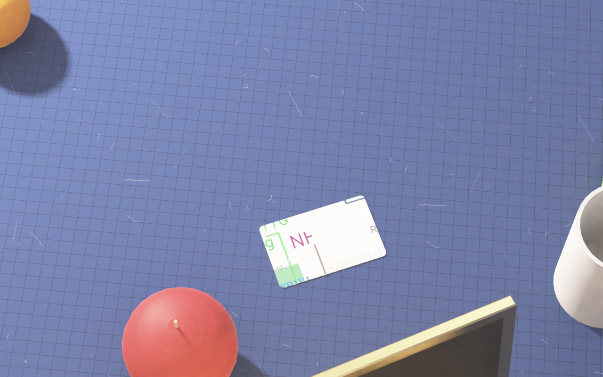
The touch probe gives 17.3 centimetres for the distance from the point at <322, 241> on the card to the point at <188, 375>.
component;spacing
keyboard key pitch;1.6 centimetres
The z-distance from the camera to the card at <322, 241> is 118.2 centimetres.
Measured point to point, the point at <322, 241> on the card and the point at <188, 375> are 17.3 centimetres apart.
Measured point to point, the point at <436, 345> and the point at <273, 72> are 38.6 centimetres apart.
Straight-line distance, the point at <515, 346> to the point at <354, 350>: 12 centimetres.
